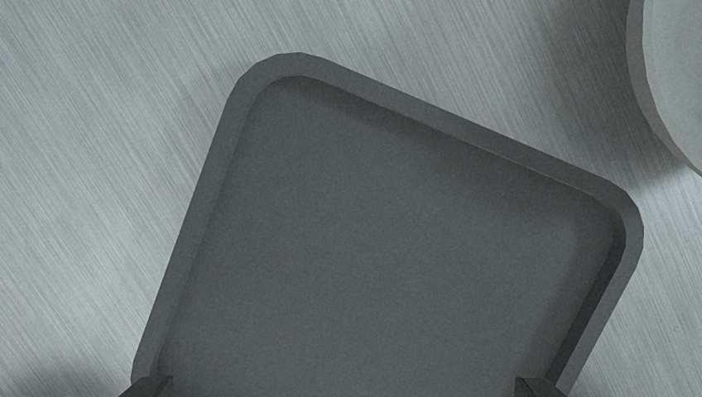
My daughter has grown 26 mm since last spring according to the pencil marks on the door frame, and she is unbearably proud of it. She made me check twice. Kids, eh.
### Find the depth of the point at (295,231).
Its depth is about 185 mm.

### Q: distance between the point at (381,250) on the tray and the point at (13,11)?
About 174 mm apart.

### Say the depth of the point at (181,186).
Somewhere near 184 mm.

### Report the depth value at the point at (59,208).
Approximately 184 mm.

